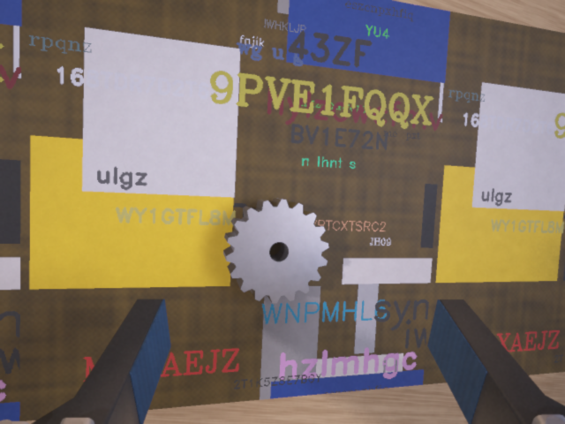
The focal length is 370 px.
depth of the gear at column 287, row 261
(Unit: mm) 170mm
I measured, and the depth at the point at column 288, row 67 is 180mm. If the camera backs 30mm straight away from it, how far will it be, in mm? 210mm
